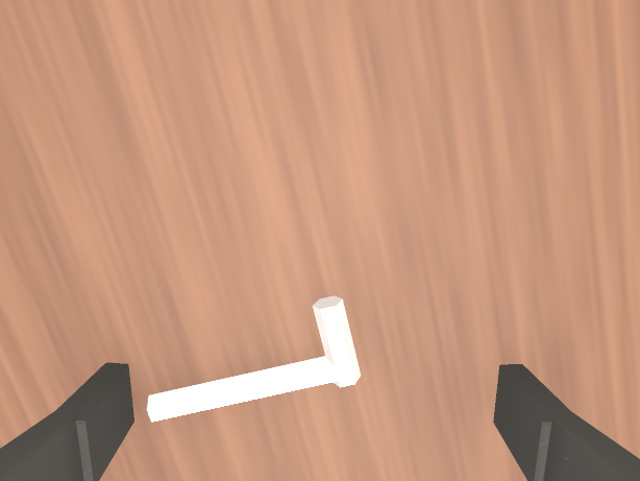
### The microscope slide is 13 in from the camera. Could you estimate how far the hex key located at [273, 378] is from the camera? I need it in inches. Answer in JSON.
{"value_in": 4.4}

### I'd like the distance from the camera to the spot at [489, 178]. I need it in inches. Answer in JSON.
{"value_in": 4.2}

